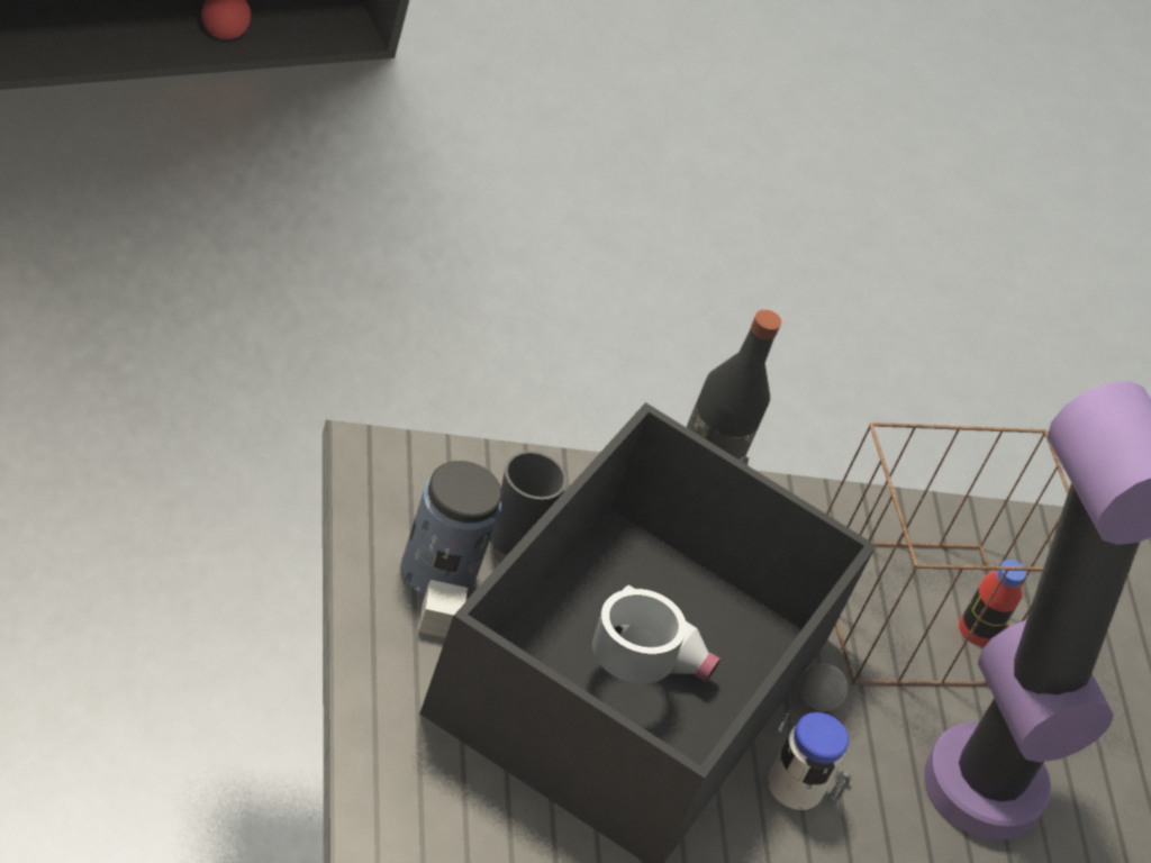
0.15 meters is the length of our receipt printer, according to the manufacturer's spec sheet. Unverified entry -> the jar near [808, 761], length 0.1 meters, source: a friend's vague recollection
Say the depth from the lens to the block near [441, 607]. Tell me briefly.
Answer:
Around 2.82 meters.
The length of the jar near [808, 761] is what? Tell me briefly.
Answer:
I'd say 0.11 meters.
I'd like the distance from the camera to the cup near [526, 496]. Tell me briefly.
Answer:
About 2.86 meters.
